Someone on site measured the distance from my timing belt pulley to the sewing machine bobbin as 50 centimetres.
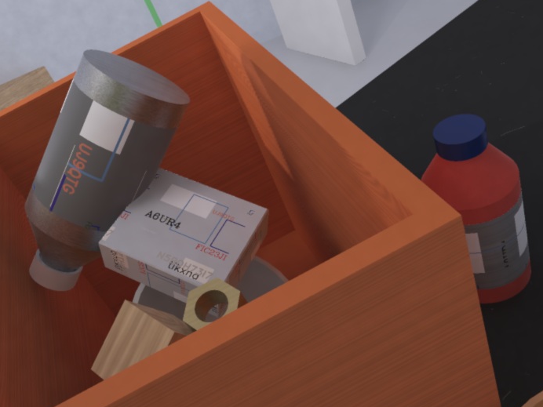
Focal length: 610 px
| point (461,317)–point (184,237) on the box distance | 16 centimetres |
